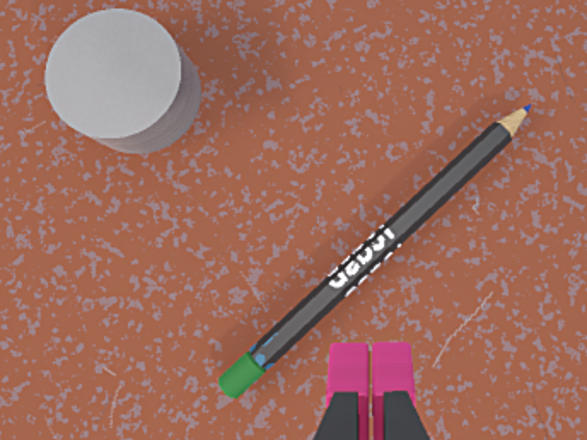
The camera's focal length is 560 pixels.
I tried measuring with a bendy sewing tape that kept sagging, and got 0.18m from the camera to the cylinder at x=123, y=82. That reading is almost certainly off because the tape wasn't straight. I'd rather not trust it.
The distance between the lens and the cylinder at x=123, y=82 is 0.19m.
